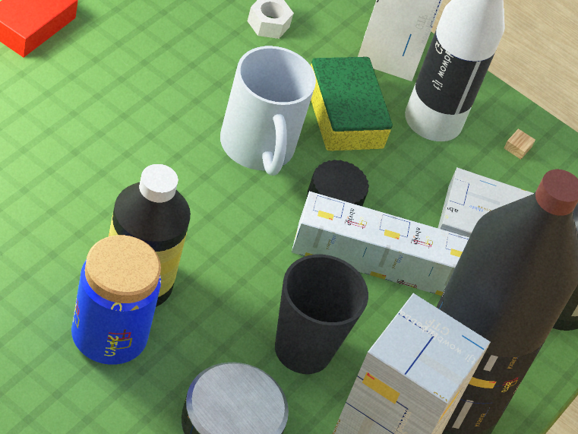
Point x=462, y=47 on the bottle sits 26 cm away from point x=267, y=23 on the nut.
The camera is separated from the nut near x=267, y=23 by 184 cm.
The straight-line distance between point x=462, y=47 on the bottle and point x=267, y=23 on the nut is 26 cm.
